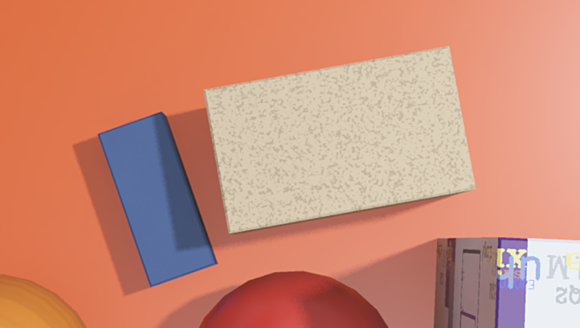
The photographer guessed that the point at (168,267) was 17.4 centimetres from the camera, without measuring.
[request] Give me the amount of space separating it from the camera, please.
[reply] roughly 52.1 centimetres
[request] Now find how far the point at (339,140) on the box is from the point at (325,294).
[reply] roughly 5.3 centimetres
